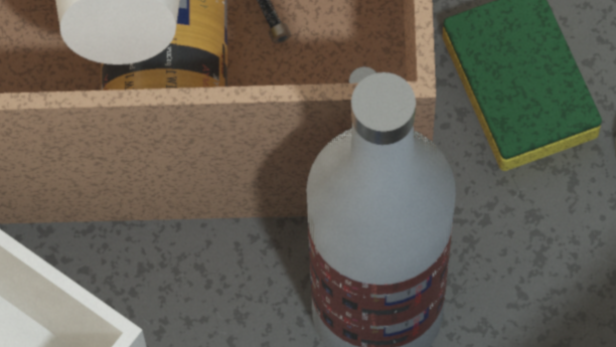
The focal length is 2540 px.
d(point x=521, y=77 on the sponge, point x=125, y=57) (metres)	0.25
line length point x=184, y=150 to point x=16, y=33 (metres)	0.19
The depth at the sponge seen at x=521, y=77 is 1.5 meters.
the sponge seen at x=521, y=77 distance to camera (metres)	1.5
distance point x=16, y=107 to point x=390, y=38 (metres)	0.28
